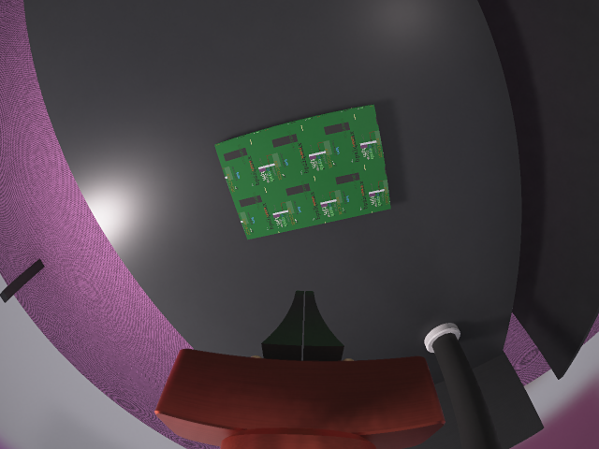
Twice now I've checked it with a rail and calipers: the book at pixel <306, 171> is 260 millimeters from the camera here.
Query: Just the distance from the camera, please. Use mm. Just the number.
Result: 260
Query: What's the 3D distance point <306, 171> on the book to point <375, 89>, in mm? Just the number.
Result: 112
